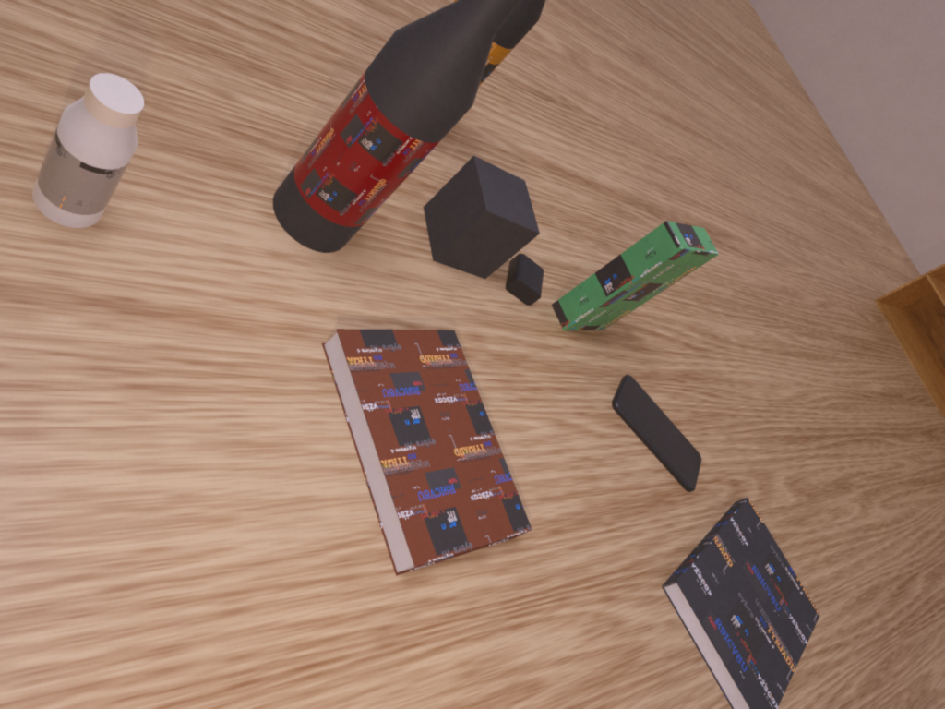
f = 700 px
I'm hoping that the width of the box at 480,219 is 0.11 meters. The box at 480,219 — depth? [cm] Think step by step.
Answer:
Actual size: about 12.2 cm
Edge pixels: (440, 262), (521, 179)
Size in pixels = sqrt((521 - 440)^2 + (262 - 179)^2) = 116 px
Distance from the camera = focal length * actual size / size in pixels = 700 * 12.2 / 116 = 73.6 cm
